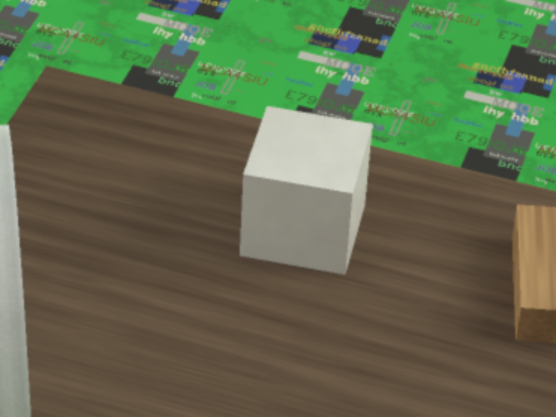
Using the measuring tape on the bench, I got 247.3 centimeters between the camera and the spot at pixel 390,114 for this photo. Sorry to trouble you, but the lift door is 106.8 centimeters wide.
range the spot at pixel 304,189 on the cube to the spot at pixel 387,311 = 6.9 centimeters
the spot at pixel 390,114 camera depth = 247.3 centimeters
